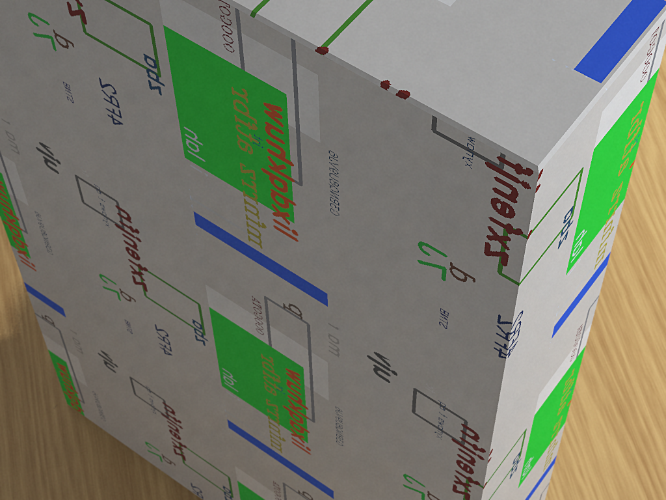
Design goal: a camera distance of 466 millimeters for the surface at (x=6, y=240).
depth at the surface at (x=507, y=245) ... 292 millimeters
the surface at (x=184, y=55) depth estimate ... 320 millimeters
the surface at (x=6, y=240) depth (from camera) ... 632 millimeters
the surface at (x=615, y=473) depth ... 563 millimeters
